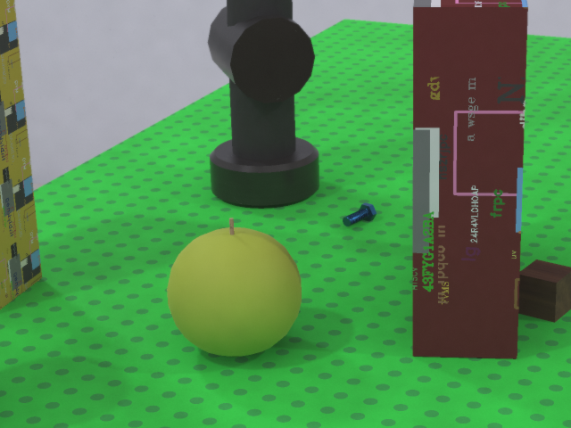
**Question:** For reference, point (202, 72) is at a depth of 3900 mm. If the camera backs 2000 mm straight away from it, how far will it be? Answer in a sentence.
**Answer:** It works out to 5900 mm.

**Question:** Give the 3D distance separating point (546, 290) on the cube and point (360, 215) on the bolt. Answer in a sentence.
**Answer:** It comes to 233 mm.

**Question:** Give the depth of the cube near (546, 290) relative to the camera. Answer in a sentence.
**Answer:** That's 1030 mm.

